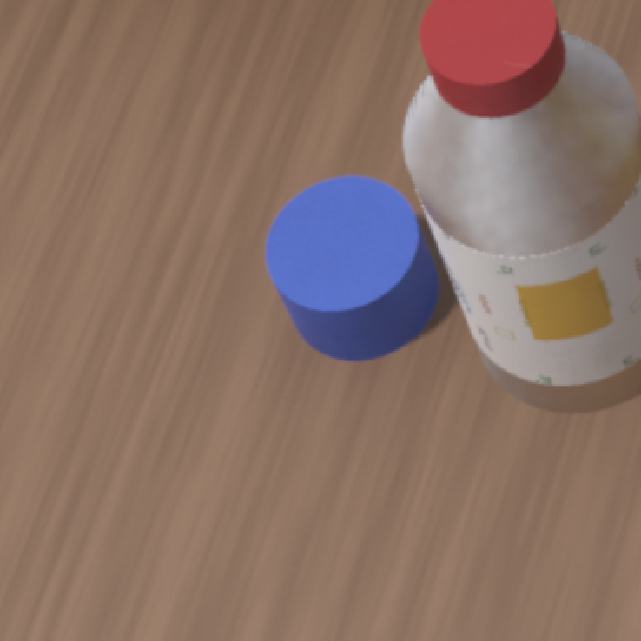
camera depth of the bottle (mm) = 631
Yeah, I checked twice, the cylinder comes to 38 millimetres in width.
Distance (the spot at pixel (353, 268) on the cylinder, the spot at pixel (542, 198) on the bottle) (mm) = 95
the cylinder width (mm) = 38
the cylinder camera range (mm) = 712
